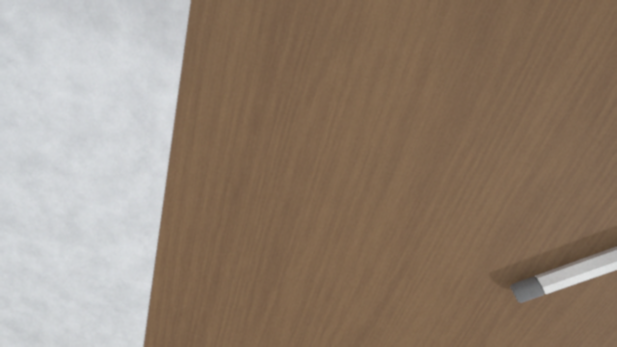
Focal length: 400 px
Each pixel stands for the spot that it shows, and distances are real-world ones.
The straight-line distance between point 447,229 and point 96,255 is 108.6 cm.
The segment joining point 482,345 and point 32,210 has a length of 110.8 cm.
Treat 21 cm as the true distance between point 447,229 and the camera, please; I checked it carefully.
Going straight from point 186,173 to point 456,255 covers 15 cm.
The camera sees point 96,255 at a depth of 113.6 cm.
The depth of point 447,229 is 21 cm.
